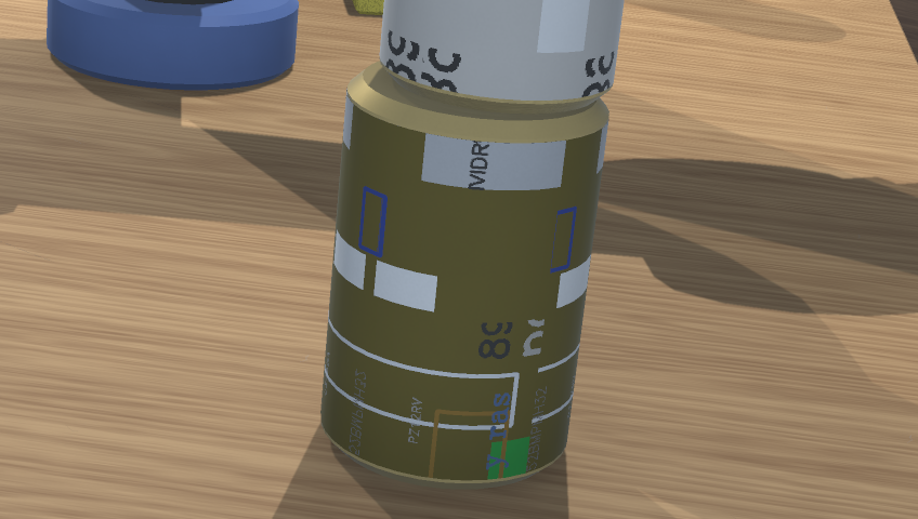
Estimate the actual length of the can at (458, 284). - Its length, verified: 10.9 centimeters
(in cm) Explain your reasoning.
True span ≈ 10.9 cm, as given
There's nothing to calculate: the length is 10.9 cm.
